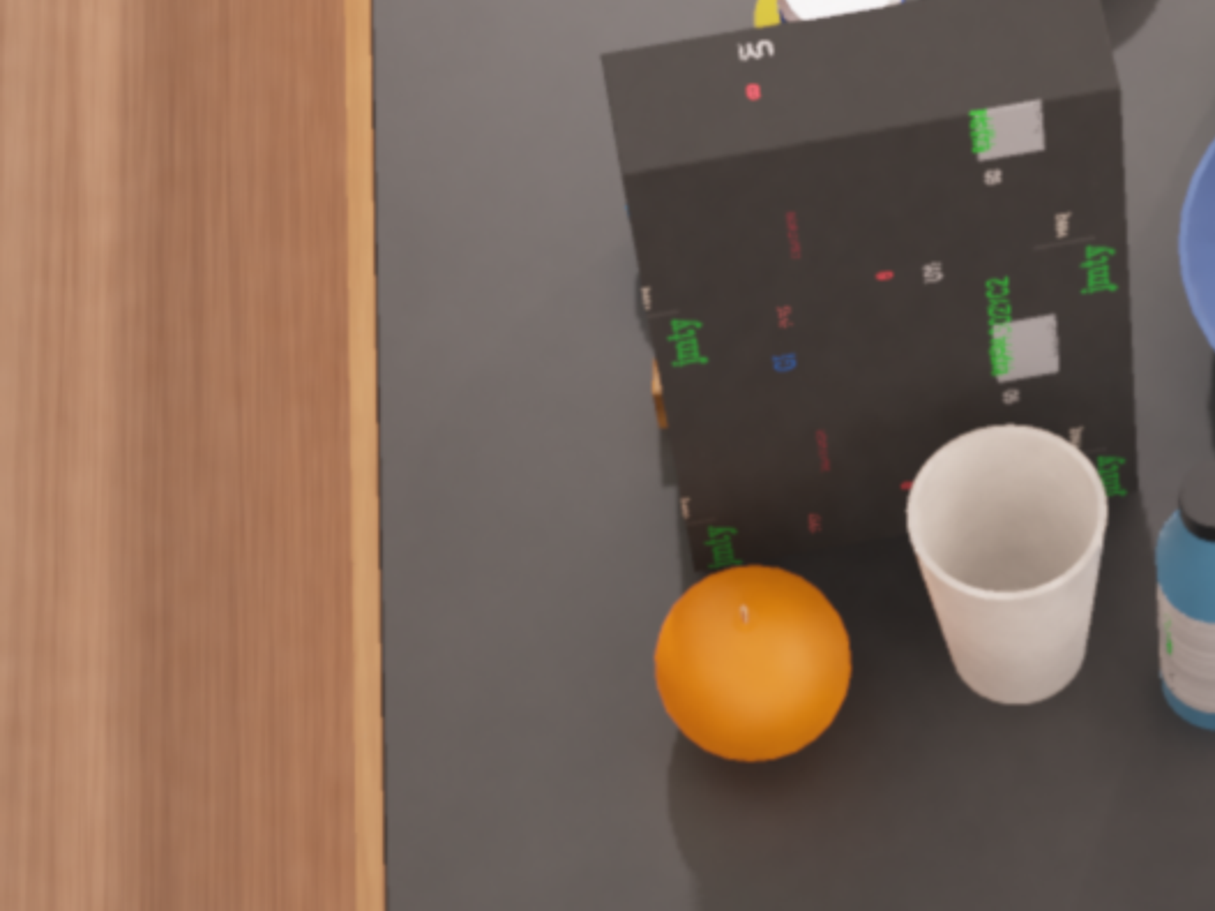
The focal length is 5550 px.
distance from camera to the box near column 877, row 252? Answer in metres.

Roughly 2.14 m

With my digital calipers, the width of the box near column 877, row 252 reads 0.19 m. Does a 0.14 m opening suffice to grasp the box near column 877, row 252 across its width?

No

